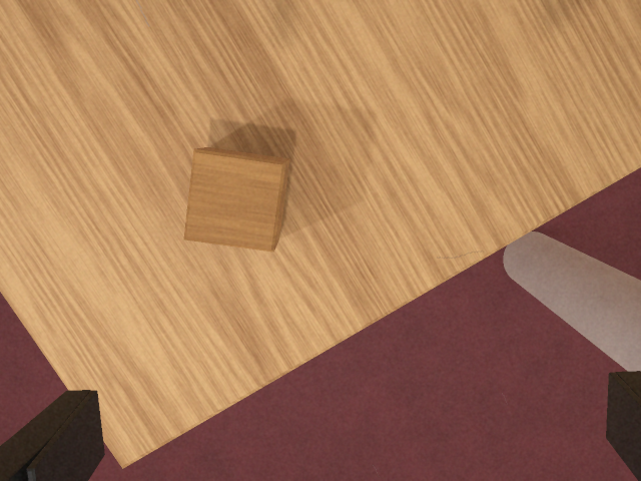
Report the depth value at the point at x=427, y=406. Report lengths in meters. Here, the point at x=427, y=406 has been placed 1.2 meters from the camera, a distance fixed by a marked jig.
1.2 meters
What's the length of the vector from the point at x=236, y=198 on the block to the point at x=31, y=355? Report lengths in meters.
1.012 meters
